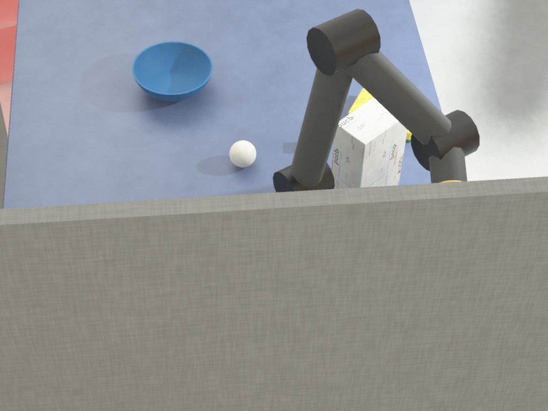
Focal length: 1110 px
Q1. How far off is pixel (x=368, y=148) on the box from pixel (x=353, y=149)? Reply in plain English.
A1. It's about 25 mm.

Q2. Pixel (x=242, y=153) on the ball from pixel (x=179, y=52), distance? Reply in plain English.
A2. roughly 277 mm

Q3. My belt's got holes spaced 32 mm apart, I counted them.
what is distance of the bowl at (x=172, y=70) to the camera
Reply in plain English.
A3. 1928 mm or so.

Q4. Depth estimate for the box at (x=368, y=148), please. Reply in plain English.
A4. Maybe 1607 mm.

